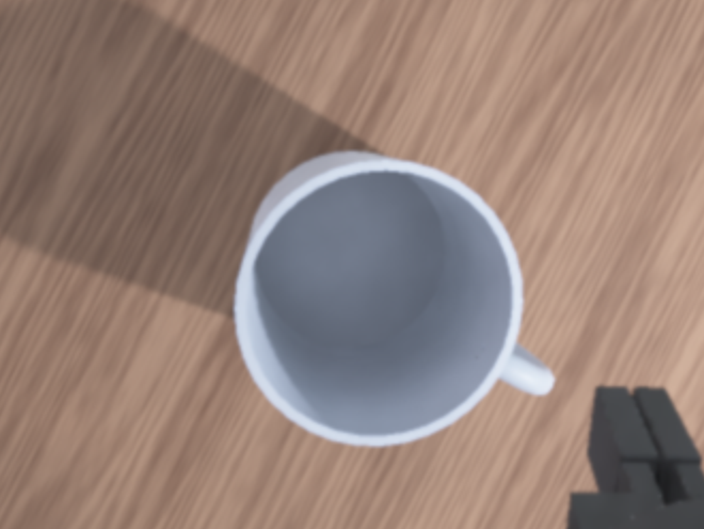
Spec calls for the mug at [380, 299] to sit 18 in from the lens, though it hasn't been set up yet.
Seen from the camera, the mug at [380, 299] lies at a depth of 13 in.
